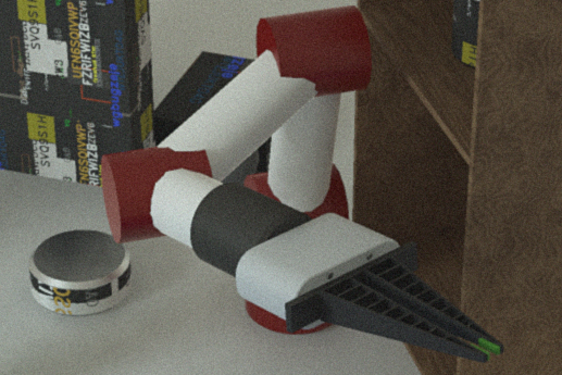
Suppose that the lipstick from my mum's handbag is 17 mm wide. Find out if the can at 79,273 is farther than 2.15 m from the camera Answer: Nope
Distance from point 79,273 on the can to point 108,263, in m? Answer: 0.03
